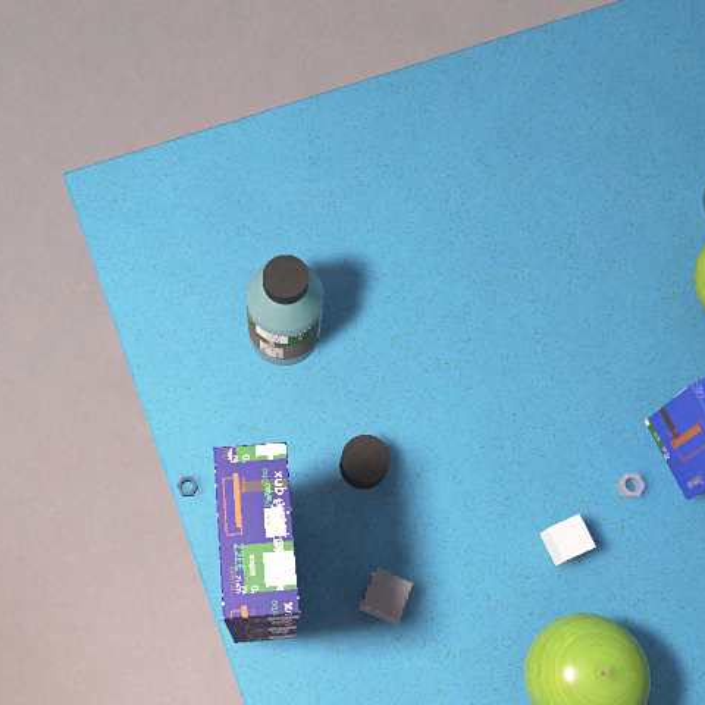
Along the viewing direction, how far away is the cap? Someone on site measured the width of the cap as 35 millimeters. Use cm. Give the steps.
Actual size = 3.5 cm (as stated)
Endpoints: (340, 461), (389, 461)
Apparent size = 389 − 340 = 49 px
Focal length ≈ 1110 px
Depth = focal length × actual size / apparent size = 1110 × 3.5 / 49 = 79.3 cm
